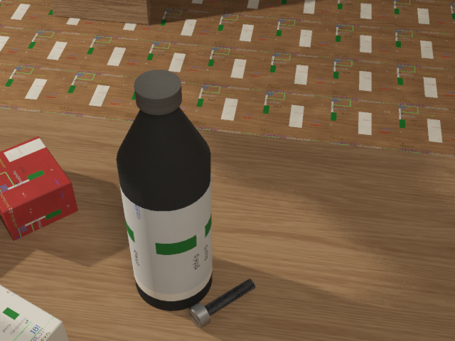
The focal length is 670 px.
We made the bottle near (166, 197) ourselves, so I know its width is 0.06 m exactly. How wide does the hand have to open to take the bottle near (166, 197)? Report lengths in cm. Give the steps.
Actual span ≈ 6.0 cm (from the question)
There's nothing to calculate: the width is 6.0 cm.
